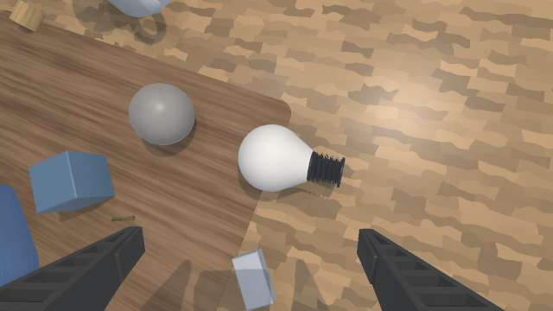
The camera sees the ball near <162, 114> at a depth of 23.2 cm.
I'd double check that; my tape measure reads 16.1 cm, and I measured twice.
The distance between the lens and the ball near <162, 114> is 16.1 cm.
